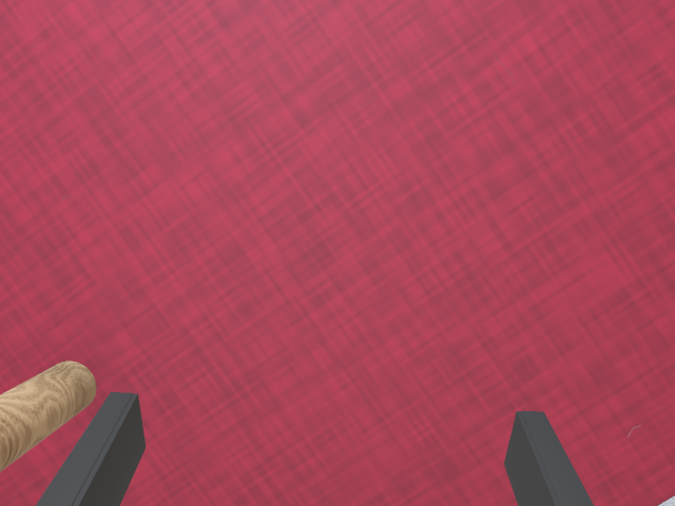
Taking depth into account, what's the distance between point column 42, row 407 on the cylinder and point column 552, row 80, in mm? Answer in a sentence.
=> Point column 42, row 407 on the cylinder and point column 552, row 80 are 228mm apart.
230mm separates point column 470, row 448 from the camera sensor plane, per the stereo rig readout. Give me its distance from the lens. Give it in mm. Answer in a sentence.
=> The distance between the lens and point column 470, row 448 is 230mm.
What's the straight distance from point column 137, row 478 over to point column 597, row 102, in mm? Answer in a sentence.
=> Taking depth into account, point column 137, row 478 and point column 597, row 102 are 254mm apart.
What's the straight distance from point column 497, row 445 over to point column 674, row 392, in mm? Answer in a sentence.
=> As the crow flies, point column 497, row 445 to point column 674, row 392 is 77mm.
